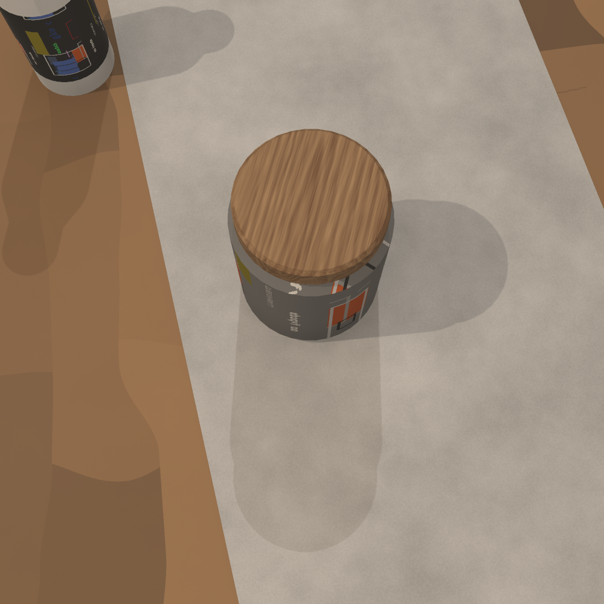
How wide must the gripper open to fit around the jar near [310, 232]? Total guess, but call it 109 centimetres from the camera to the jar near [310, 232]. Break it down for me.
Distance ≈ 35.3 cm
Edges: (229, 234), (392, 234)
Size in pixels = 392 - 229 = 163 px
Focal length ≈ 770 px
Real size = distance × size in pixels / focal length = 35.3 × 163 / 770 = 7.5 cm
